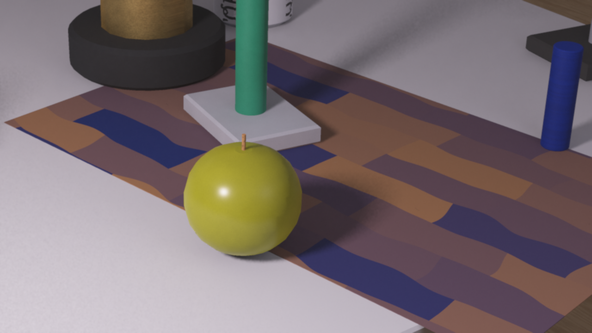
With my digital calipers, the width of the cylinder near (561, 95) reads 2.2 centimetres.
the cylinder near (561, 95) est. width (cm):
2.2
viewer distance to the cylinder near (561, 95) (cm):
90.8
